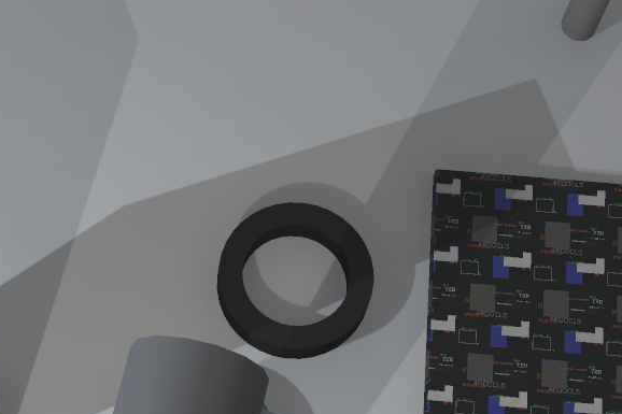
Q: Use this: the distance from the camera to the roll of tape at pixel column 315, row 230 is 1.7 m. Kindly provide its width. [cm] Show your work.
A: Depth = 170.0 cm (as stated)
Endpoints: (217, 280), (372, 280)
Apparent span = 372 - 217 = 155 px
Focal length ≈ 2310 px
Physical span = depth × apparent span / focal length = 170.0 × 155 / 2310 = 11.4 cm
